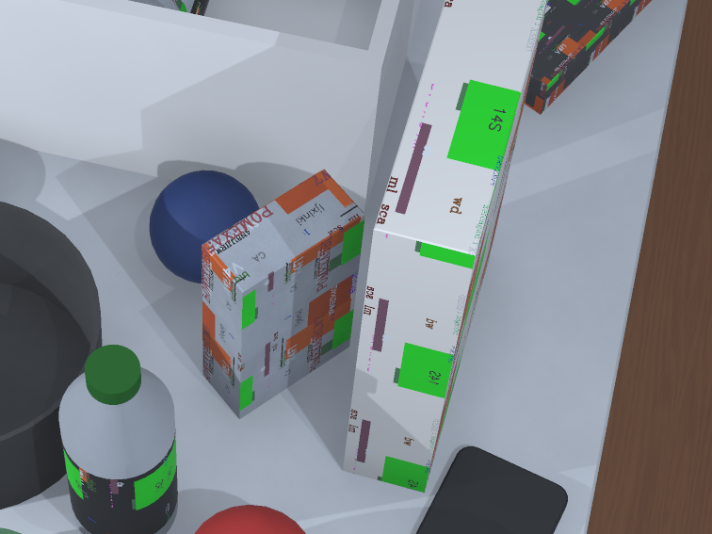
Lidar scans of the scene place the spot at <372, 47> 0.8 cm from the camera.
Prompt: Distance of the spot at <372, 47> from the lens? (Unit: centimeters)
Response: That 0.8 cm doesn't fit this picture. I'd estimate 121.5 cm.

